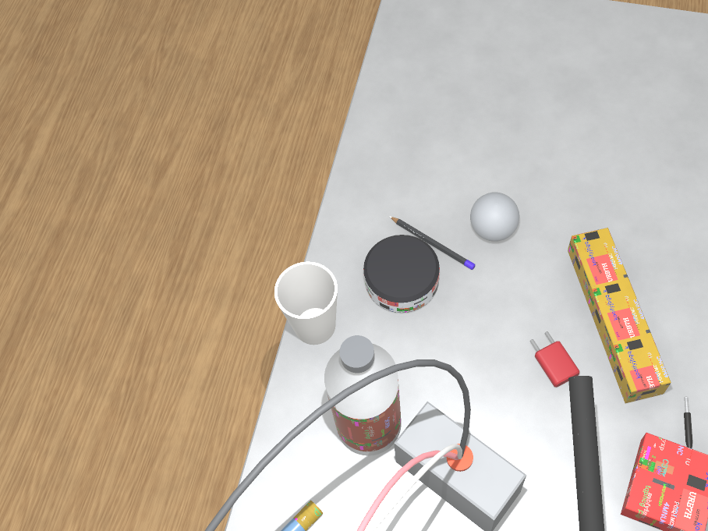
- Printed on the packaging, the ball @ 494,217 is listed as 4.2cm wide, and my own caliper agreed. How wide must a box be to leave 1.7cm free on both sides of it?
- That comes to 7.6cm.
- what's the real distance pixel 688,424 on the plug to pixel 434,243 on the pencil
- Straight line: 25.6cm.
